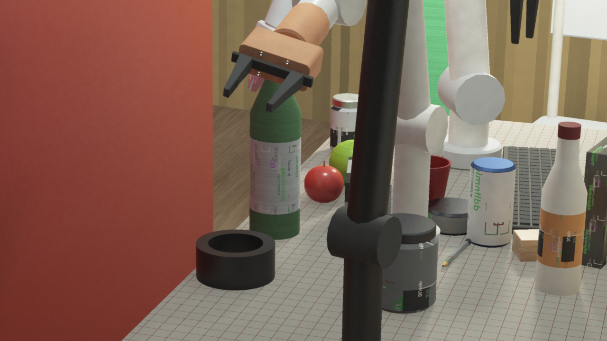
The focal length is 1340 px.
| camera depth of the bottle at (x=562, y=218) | 1.77 meters |
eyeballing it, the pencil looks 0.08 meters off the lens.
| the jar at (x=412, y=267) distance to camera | 1.71 meters |
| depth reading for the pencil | 1.93 meters |
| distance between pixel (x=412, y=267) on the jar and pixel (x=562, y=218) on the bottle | 0.22 meters |
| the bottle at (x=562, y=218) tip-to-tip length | 0.24 meters |
